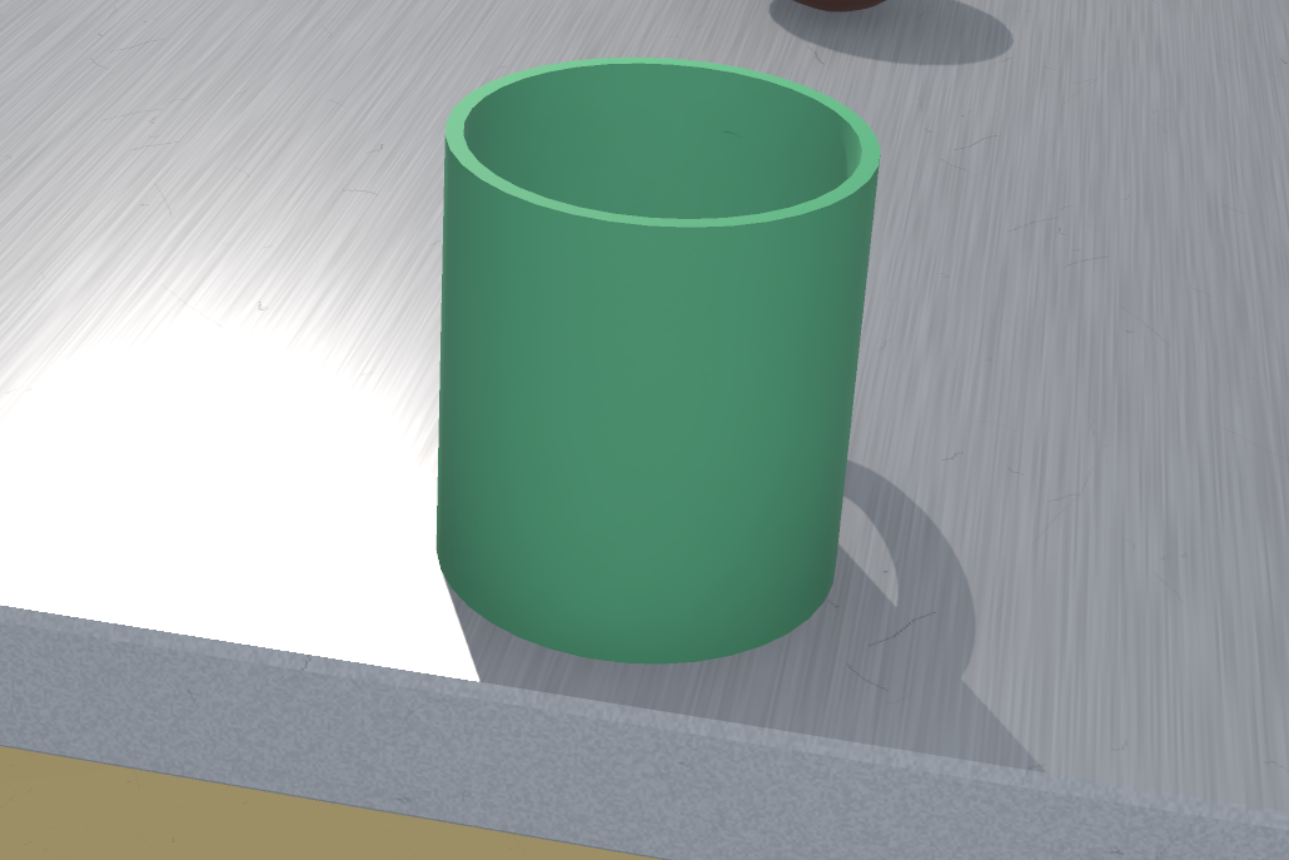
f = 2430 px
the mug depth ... 38 centimeters.
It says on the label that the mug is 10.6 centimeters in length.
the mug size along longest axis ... 10.6 centimeters.
